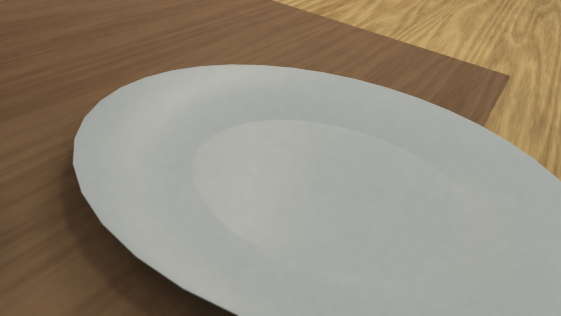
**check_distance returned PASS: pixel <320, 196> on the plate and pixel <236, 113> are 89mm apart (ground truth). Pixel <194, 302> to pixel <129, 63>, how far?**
239mm

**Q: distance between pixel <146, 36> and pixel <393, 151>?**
226mm

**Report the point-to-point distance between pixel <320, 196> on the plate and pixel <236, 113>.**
89mm

